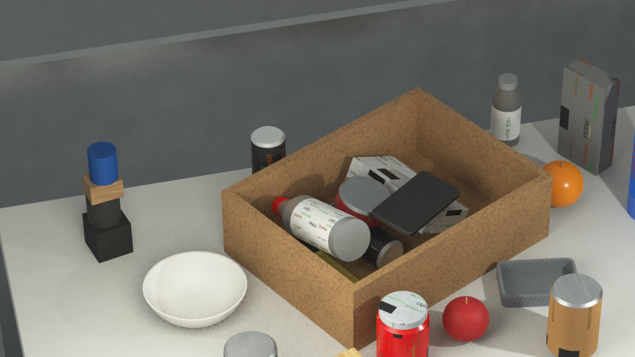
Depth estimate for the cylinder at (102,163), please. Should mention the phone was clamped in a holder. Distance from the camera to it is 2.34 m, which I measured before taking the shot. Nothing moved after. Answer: 2.34 m
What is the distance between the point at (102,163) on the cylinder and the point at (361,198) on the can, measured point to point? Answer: 0.3 m
